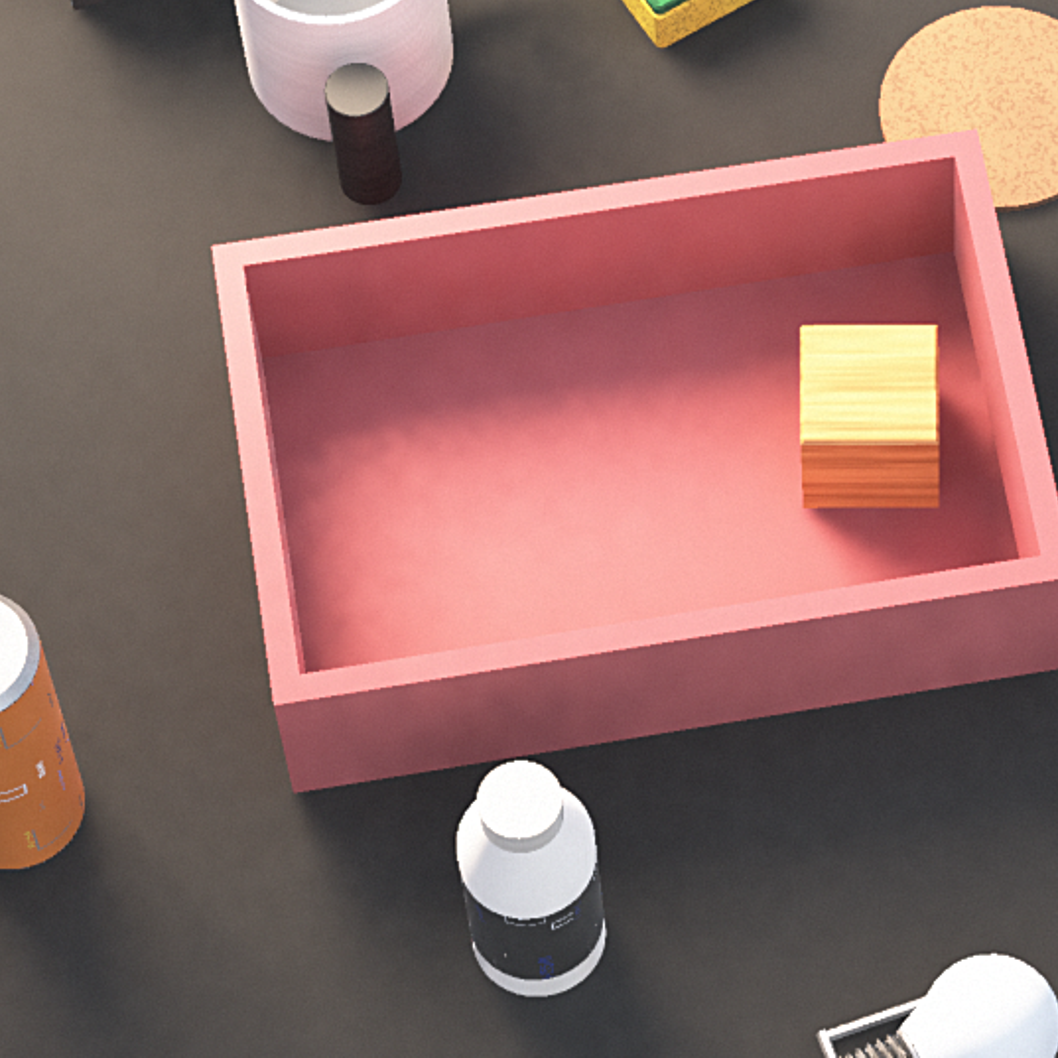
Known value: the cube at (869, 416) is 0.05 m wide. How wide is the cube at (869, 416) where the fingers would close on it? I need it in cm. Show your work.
Physical size ≈ 5.0 cm (from the question)
Answer: 5.0 cm
